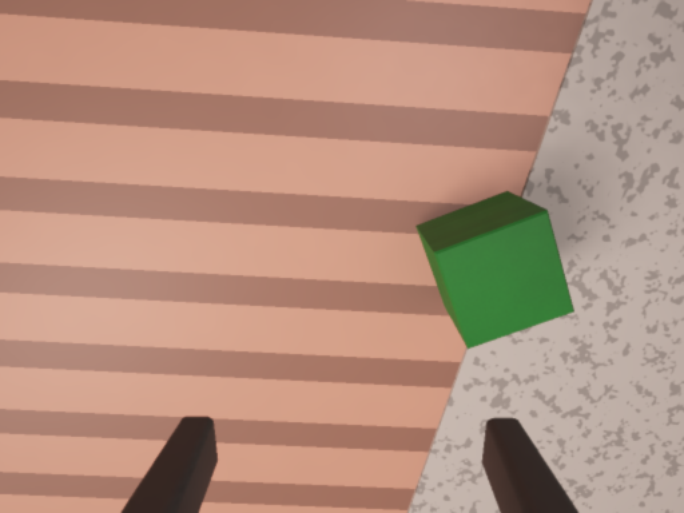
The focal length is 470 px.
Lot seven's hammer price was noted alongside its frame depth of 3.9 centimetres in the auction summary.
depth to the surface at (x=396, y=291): 20 centimetres.
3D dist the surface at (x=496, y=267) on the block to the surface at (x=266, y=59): 11 centimetres.
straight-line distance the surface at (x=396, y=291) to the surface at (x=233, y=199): 8 centimetres.
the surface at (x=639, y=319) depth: 20 centimetres.
